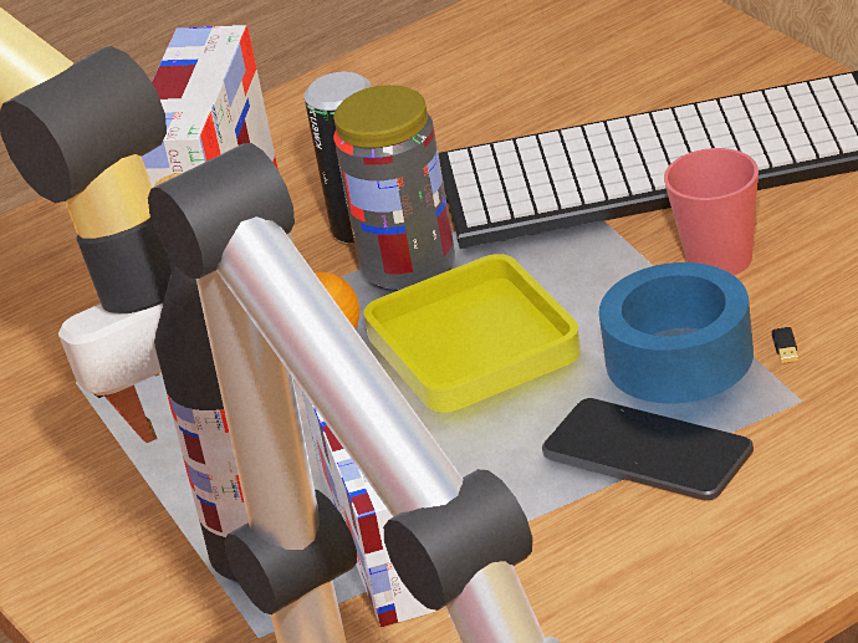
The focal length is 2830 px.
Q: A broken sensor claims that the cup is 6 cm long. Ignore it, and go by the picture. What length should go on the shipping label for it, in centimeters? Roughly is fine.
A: 9 cm.
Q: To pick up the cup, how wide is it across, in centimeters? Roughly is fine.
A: 6 cm.
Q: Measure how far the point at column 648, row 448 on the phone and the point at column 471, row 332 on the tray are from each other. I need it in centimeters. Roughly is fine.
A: 21 cm.
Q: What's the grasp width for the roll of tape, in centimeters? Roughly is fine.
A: 11 cm.
